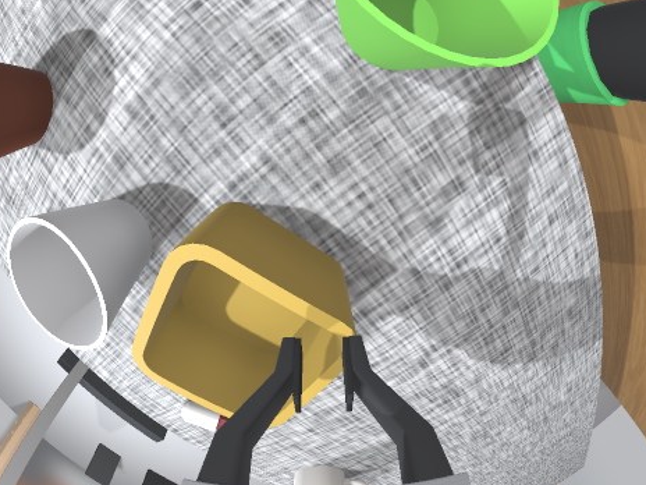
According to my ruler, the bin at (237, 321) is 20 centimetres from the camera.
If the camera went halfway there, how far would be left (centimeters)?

10 centimetres

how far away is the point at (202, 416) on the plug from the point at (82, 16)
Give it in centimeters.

34 centimetres

